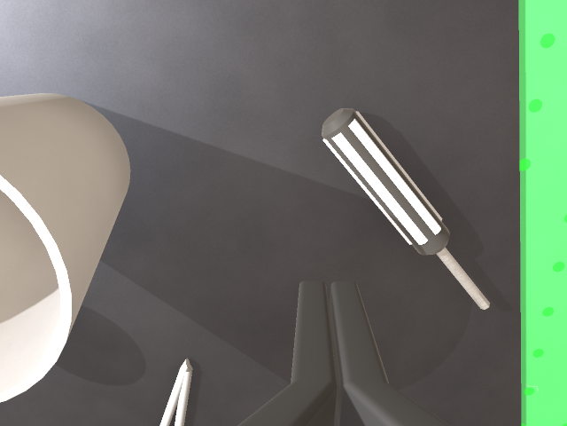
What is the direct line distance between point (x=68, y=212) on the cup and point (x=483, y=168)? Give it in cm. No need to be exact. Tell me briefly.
About 17 cm apart.
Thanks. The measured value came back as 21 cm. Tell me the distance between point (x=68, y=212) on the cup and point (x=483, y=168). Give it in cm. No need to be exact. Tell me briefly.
I get 21 cm.
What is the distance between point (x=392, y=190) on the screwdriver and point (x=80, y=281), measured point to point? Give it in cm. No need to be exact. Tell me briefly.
Straight line: 15 cm.
